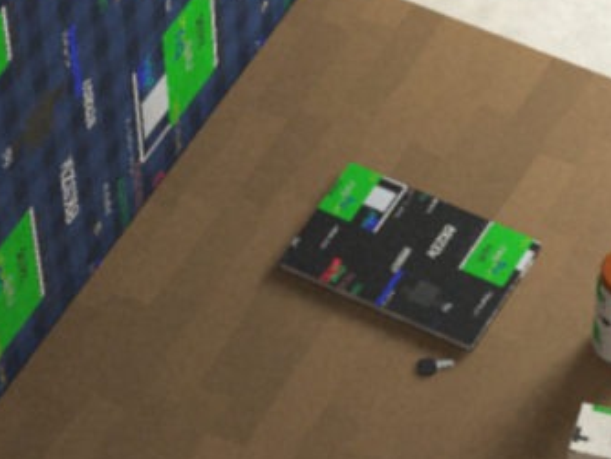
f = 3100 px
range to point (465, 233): 3.42 metres
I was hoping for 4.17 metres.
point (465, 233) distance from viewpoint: 3.42 metres
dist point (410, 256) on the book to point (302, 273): 0.12 metres
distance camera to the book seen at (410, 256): 3.4 metres
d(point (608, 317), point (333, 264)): 0.32 metres
